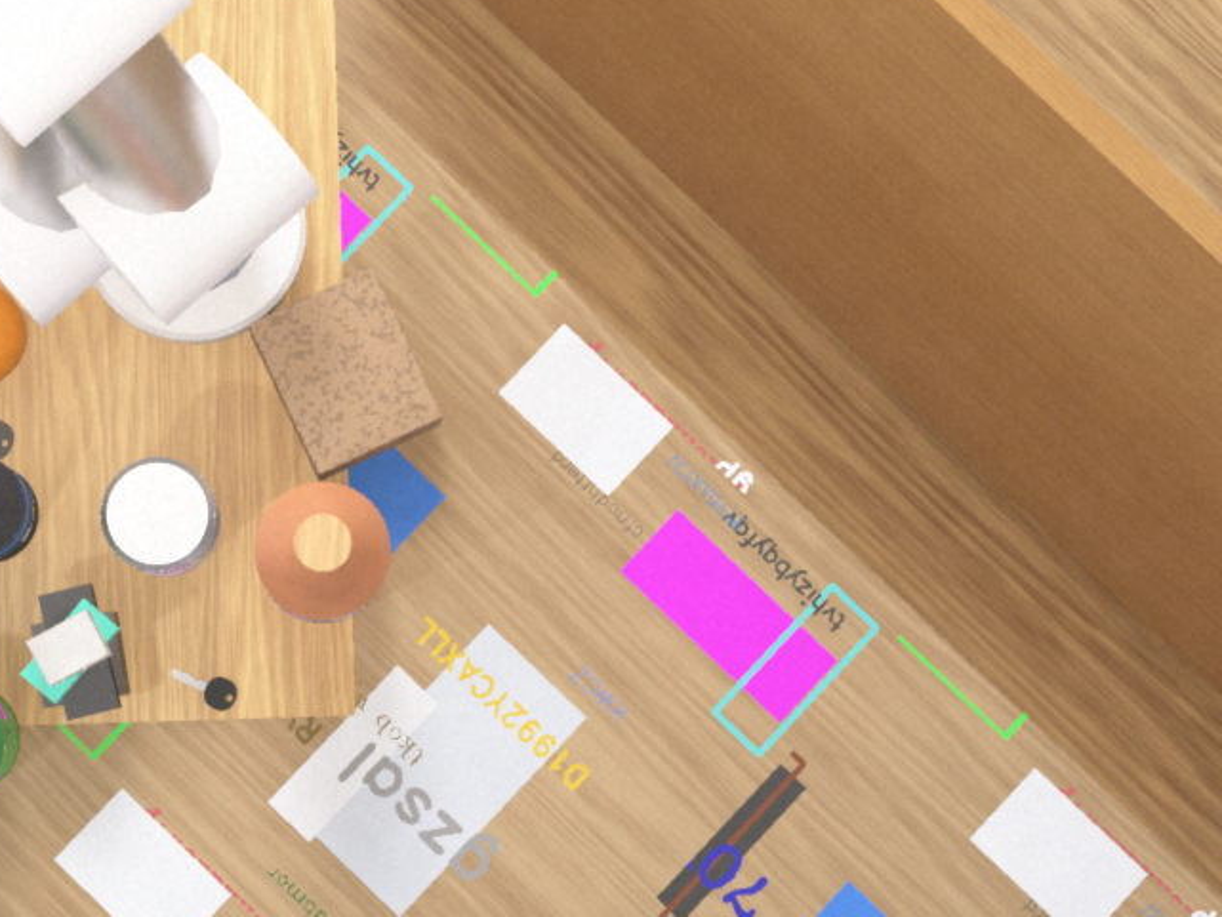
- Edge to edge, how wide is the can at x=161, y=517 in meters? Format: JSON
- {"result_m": 0.07}
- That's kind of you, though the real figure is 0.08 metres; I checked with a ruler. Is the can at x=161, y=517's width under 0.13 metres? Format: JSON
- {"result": true}
